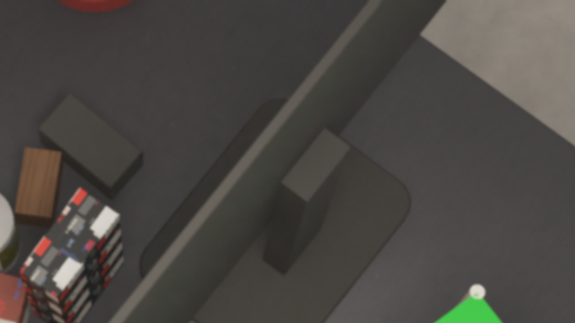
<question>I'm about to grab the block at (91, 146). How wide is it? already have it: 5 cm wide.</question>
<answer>5 cm</answer>
